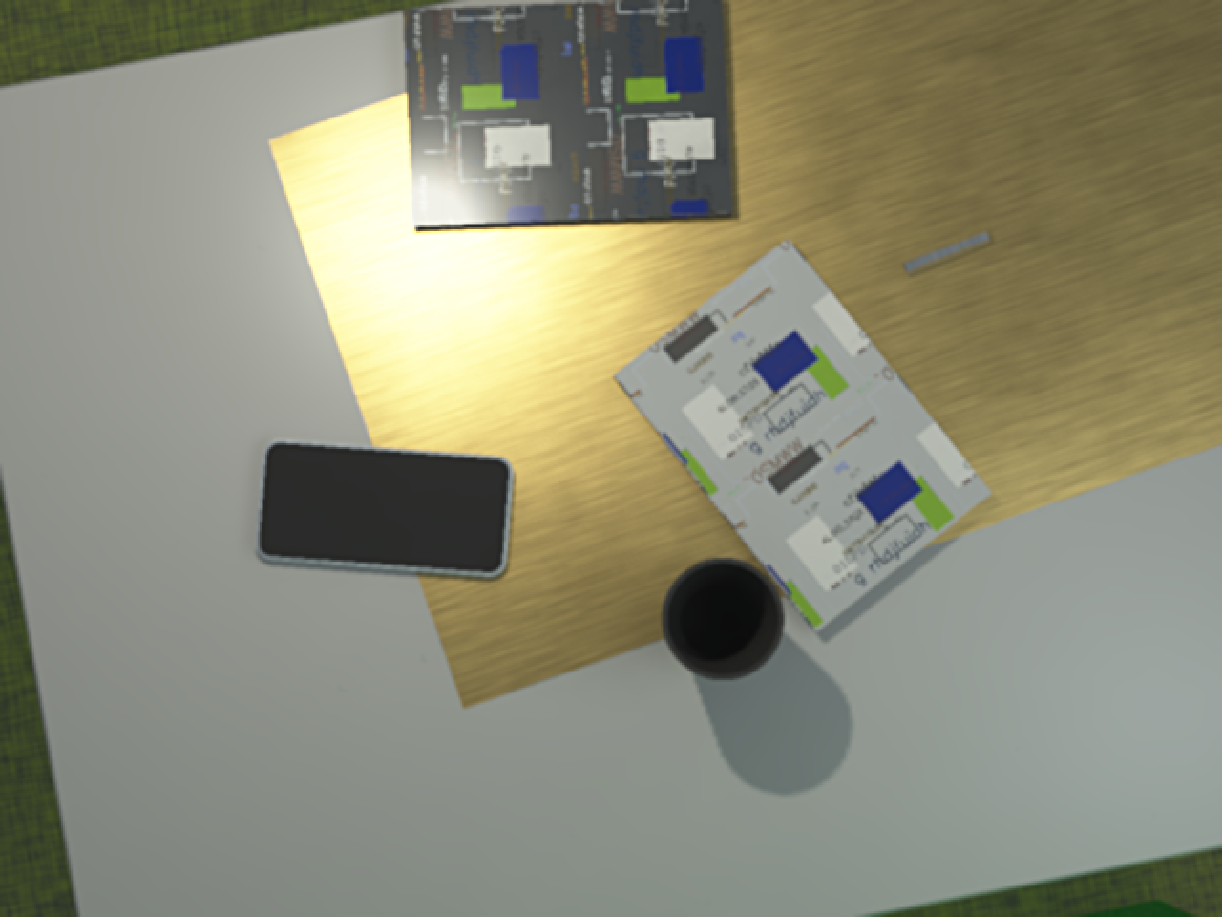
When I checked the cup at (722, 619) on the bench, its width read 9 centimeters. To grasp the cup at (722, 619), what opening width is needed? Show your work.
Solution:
True size: about 9.0 cm (from the question)
So the width is 9.0 cm.
